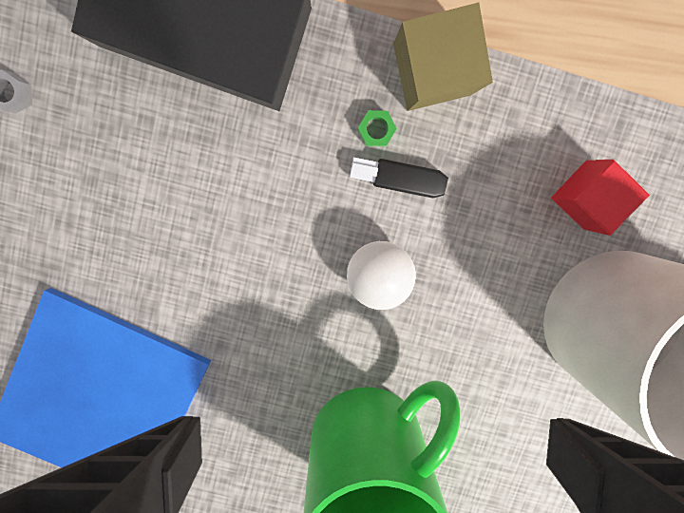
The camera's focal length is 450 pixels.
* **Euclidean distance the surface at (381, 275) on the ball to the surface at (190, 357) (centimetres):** 13.5
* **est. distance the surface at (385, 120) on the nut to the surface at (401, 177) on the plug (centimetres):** 3.3
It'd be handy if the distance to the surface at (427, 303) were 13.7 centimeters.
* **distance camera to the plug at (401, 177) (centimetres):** 26.1
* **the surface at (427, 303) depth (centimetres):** 28.7
